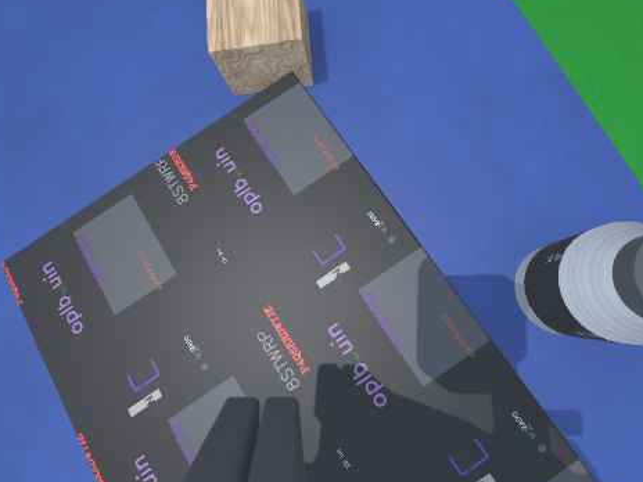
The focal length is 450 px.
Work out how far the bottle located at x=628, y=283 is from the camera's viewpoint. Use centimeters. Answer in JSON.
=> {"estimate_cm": 14.7}
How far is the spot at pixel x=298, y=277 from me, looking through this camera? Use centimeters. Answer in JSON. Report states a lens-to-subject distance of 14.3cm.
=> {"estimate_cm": 14.3}
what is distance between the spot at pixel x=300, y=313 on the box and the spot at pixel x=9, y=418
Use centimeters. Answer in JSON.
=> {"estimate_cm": 20}
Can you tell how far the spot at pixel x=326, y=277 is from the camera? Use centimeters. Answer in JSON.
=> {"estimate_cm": 14.2}
